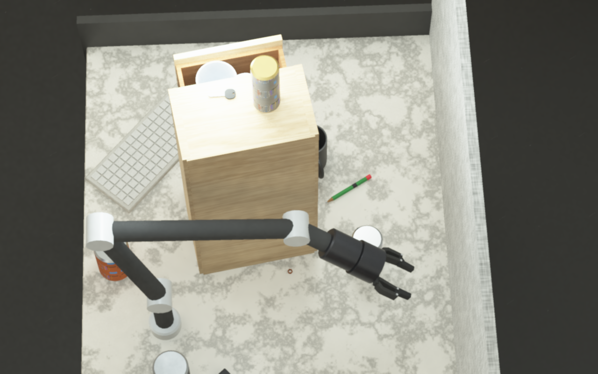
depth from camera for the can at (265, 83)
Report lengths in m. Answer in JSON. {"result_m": 3.13}
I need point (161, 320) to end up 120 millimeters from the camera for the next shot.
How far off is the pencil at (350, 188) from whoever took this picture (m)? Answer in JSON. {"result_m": 3.77}
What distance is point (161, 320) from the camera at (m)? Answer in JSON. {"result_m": 3.56}
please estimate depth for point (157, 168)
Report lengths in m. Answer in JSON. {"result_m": 3.79}
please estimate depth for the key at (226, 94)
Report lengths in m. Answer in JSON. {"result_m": 3.25}
